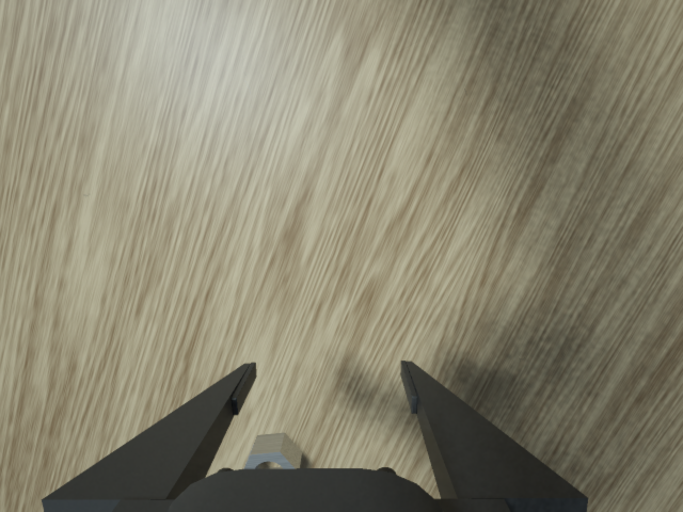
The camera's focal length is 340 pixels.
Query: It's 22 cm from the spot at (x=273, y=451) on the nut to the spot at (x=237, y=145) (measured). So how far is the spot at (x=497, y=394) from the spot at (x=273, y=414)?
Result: Approx. 17.4 cm.
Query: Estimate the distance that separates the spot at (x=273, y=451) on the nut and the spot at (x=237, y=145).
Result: 22 cm.
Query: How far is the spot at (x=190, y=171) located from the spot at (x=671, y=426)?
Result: Approx. 40.6 cm.
